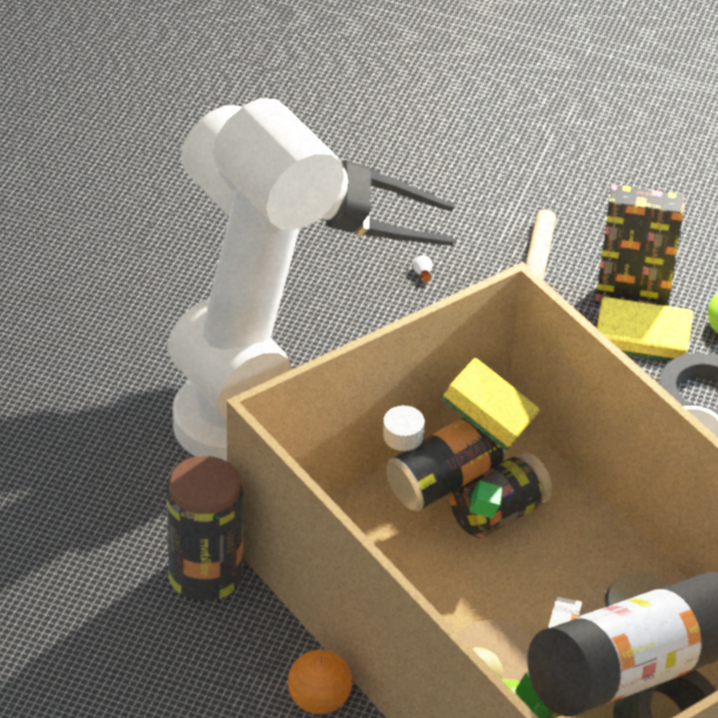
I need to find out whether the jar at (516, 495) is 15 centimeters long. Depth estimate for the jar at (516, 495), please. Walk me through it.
True size ≈ 11.6 cm
Edges: (456, 519), (546, 470)
Size in the image = √((546 - 456)² + (519 - 470)²) = 102 px
Focal length ≈ 2500 px
Distance from the camera = focal length × true size / size in the image = 2500 × 11.6 / 102 = 284.3 cm
